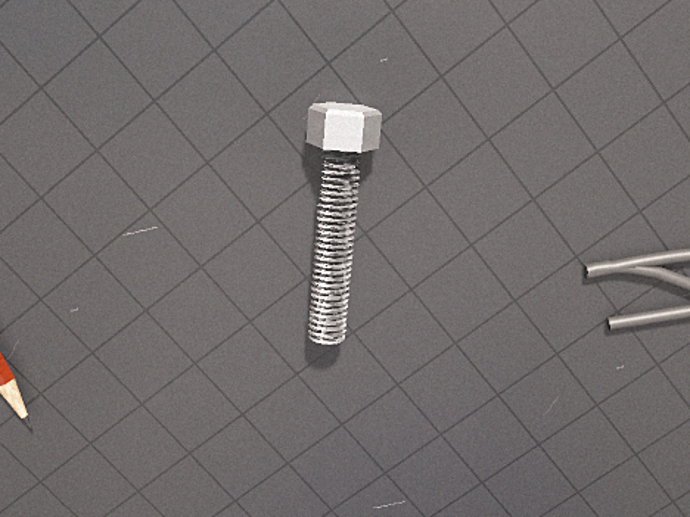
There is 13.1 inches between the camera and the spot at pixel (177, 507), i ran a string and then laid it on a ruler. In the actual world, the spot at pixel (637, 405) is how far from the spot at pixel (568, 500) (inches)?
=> It comes to 1.8 inches.
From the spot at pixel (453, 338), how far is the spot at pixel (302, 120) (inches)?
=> Straight line: 3.7 inches.
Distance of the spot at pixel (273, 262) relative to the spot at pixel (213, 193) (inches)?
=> It comes to 1.3 inches.
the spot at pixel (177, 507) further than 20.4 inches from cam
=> no
